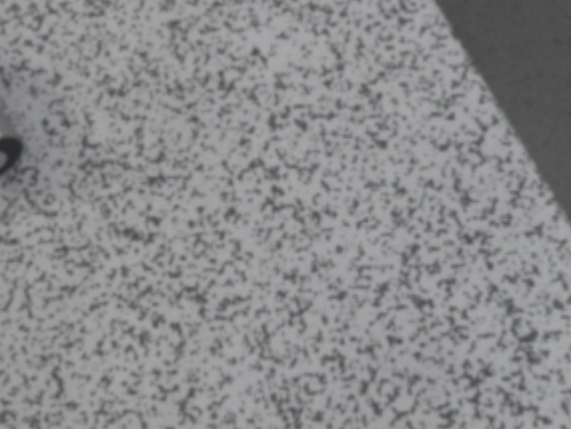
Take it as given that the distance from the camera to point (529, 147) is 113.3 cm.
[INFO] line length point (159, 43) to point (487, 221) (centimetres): 11.7
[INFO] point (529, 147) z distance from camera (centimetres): 113.3
